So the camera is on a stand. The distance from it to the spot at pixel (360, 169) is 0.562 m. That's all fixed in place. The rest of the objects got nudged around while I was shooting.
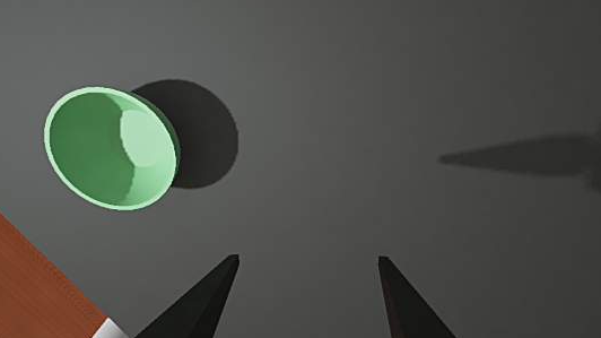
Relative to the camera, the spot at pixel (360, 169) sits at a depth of 0.562 m.
